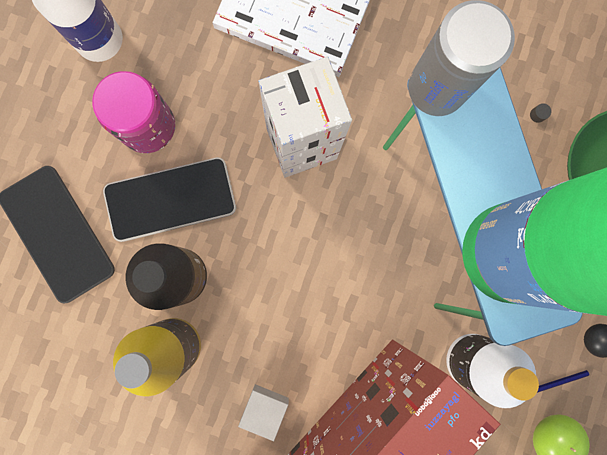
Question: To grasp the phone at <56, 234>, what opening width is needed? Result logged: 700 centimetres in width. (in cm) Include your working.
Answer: 700 centimetres can't be right, so I'll go by the picture.
Depth: about 79.1 cm
Edges: (28, 251), (84, 217)
Size in pixels = sqrt((84 - 28)^2 + (251 - 217)^2) = 66 px
Focal length: about 660 px
Actual size = depth * size in pixels / focal length = 79.1 * 66 / 660 = 7.9 cm
